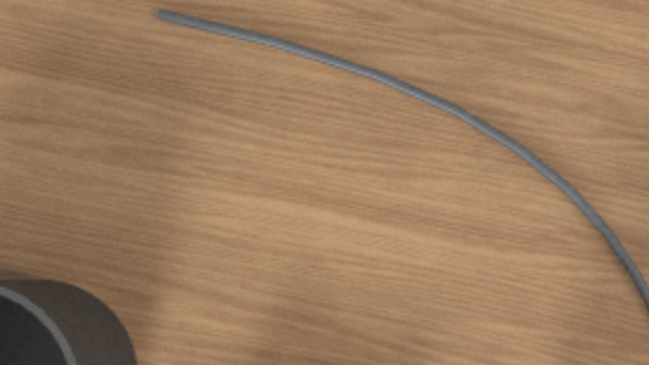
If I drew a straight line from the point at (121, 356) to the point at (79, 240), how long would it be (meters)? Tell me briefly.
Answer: Taking depth into account, the point at (121, 356) and the point at (79, 240) are 0.057 metres apart.
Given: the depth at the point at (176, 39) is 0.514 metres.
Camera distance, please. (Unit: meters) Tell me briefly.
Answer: Measured from the camera, the point at (176, 39) is 0.514 metres away.
